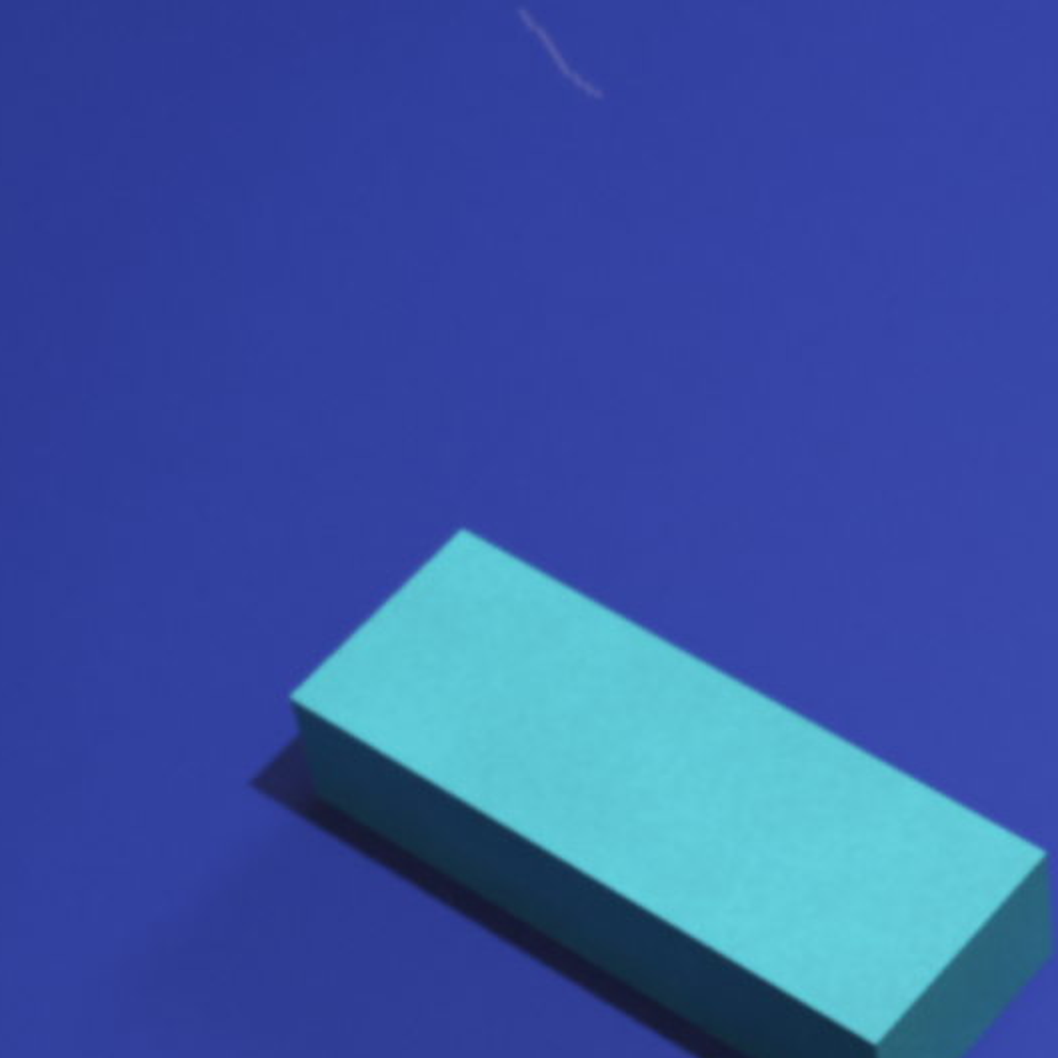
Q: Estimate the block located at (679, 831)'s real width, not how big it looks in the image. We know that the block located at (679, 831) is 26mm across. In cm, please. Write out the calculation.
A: Real size = 2.6 cm (given)
There's nothing to calculate: the width is 2.6 cm.
